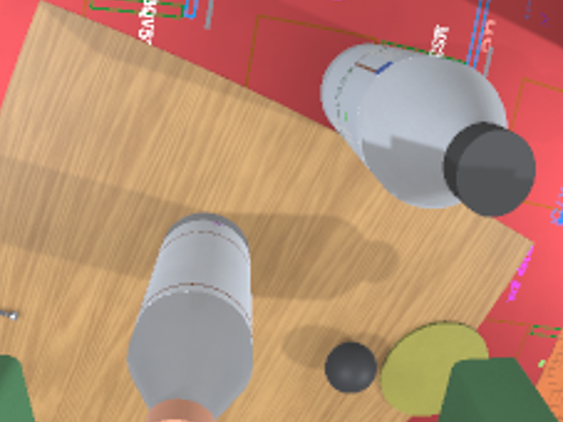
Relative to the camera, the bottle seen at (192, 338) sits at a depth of 23.8 centimeters.
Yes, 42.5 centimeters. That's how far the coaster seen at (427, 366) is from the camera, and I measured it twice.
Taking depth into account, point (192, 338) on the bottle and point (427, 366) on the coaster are 25.5 centimeters apart.
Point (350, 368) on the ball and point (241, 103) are 20 centimeters apart.
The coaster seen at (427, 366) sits 42.5 centimeters from the camera.
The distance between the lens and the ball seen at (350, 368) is 38.2 centimeters.
